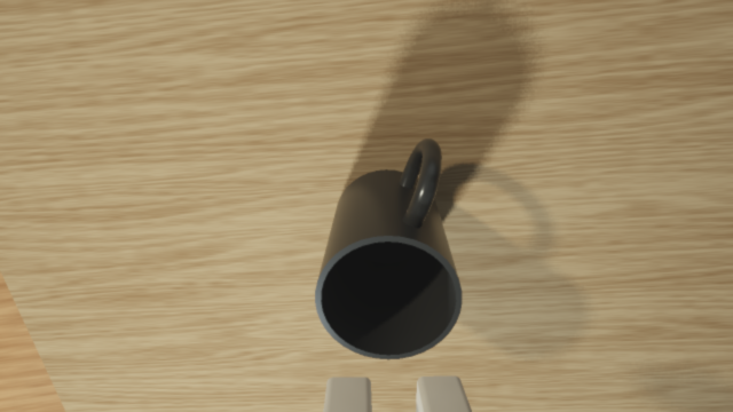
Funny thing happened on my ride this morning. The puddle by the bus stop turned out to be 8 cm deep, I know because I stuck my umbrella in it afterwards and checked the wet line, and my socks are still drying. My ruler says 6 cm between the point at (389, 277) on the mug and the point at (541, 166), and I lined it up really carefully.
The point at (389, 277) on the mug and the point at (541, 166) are 6 cm apart.
